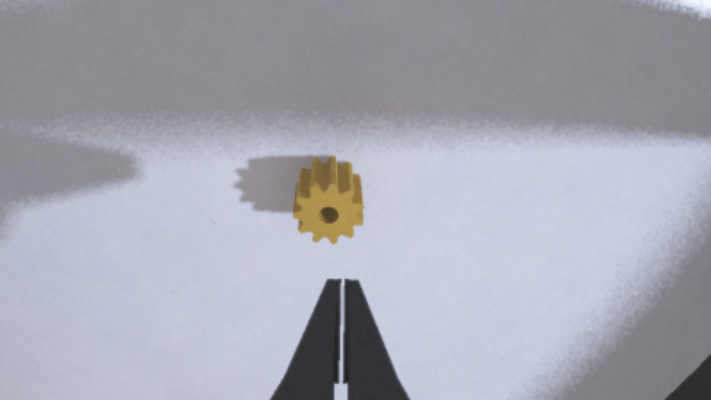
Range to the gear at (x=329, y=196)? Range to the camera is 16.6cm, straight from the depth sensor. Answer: 16.6cm
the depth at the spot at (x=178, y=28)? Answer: approximately 15.3cm
